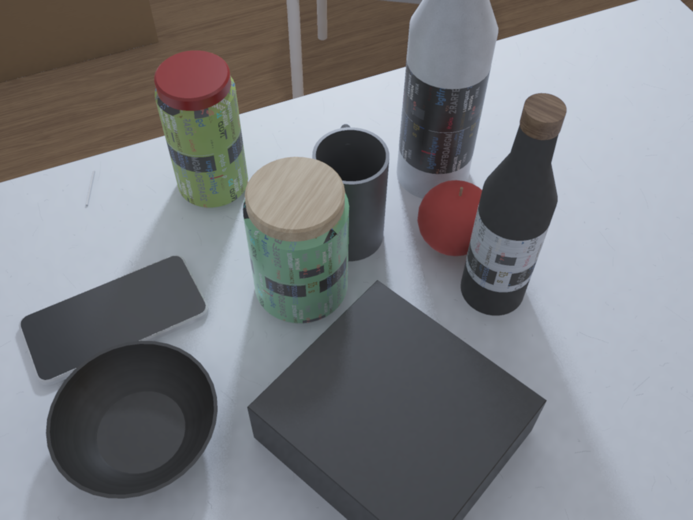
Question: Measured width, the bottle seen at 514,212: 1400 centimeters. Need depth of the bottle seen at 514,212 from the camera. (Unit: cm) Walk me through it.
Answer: 1400 centimeters can't be right, so I'll go by the picture.
Actual size ~ 5.8 cm
Edge pixels: (481, 192), (553, 215)
Apparent size = sqrt((553 - 481)**2 + (215 - 192)**2) = 76 px
Focal length ~ 770 px
Depth = focal length * actual size / apparent size = 770 * 5.8 / 76 = 58.8 cm
